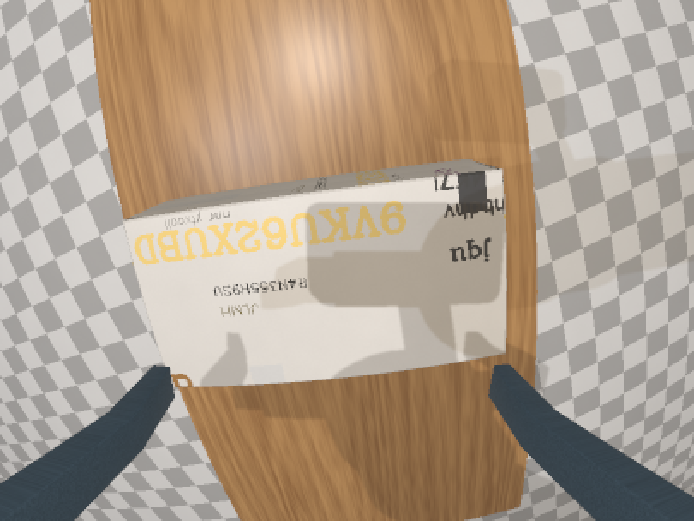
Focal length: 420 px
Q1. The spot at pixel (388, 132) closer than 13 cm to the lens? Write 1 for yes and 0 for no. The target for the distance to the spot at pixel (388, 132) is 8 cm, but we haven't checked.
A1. 0

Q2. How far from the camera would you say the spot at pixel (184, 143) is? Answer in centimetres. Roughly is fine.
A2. 19 cm

